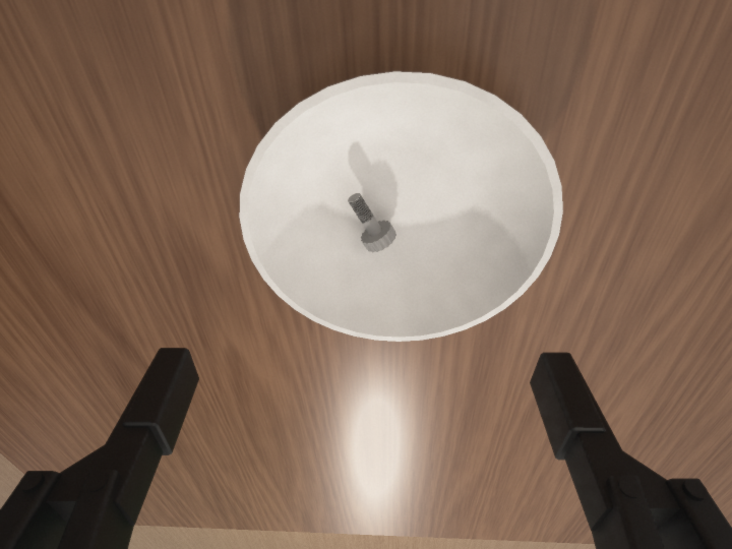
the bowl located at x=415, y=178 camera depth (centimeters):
17.7
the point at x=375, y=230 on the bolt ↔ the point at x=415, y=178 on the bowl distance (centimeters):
2.6
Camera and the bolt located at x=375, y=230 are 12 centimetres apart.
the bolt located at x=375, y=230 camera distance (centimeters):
12
